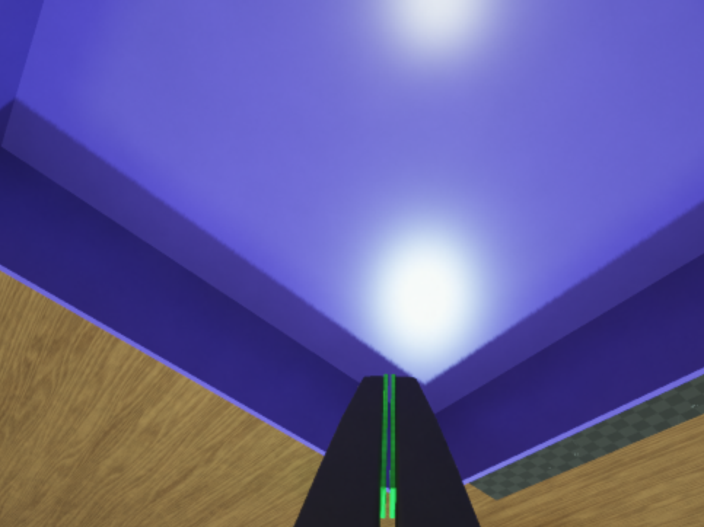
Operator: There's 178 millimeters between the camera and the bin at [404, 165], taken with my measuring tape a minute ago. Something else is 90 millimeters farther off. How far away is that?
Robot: 268 millimeters
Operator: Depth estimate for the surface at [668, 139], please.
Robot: 155 millimeters
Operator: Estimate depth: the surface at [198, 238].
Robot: 215 millimeters
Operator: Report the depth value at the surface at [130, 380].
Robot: 1358 millimeters
